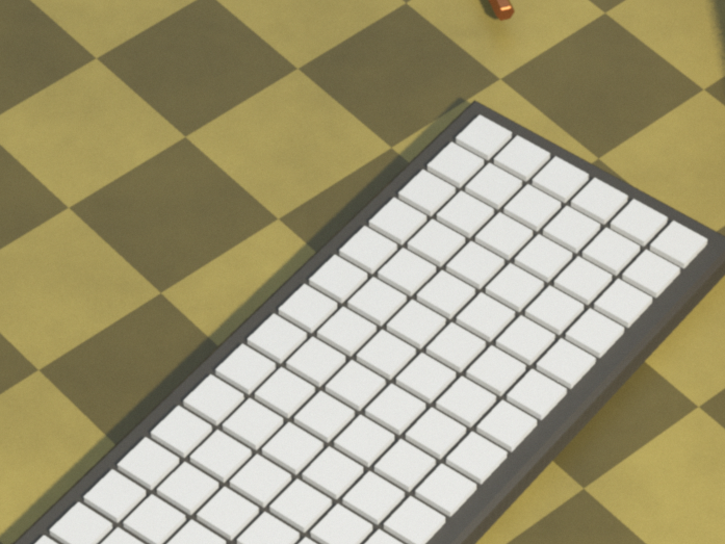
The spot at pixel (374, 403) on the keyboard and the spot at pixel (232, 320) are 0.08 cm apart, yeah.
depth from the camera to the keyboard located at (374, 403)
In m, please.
1.26 m
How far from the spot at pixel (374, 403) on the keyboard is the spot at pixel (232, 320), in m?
That 0.08 cm doesn't fit this picture. I'd estimate 0.08 m.
